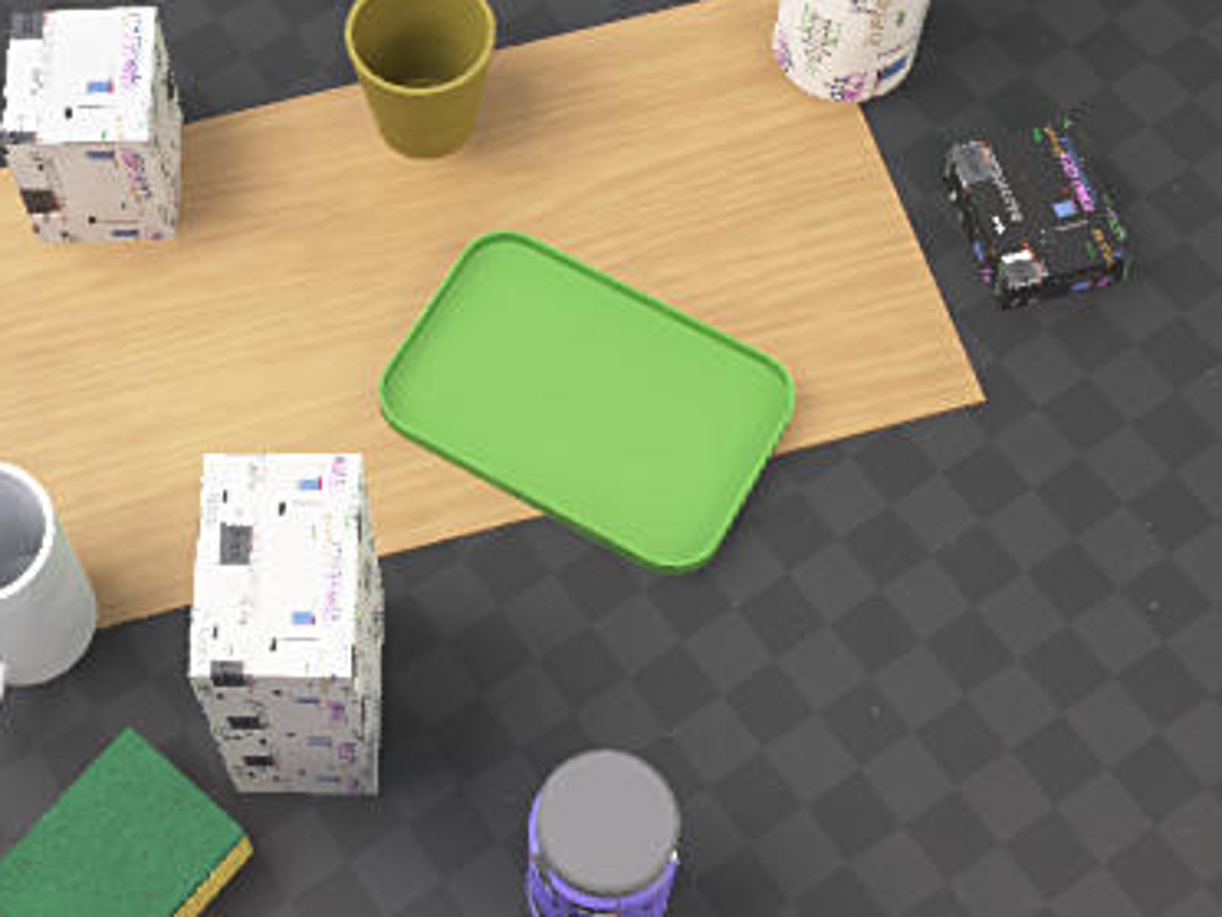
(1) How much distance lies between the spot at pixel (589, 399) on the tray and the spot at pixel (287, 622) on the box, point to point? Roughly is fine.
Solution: about 0.27 m
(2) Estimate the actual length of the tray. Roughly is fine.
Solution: about 0.18 m
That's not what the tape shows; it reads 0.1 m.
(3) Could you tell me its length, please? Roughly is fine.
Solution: 0.1 m
